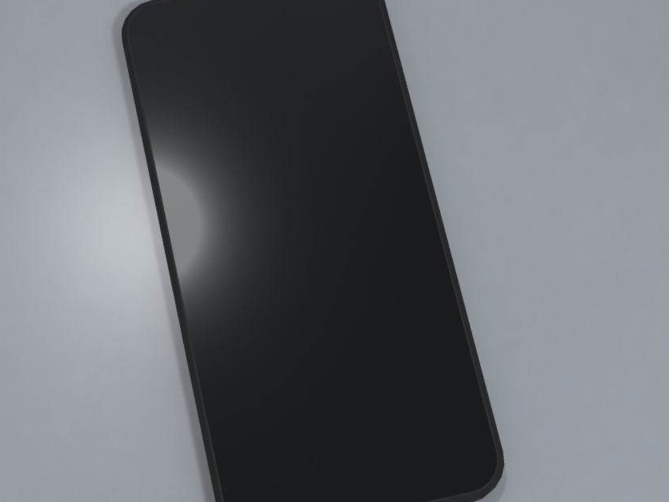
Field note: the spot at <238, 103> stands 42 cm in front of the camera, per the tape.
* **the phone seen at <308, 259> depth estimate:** 40.8 cm
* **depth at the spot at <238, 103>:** 42 cm
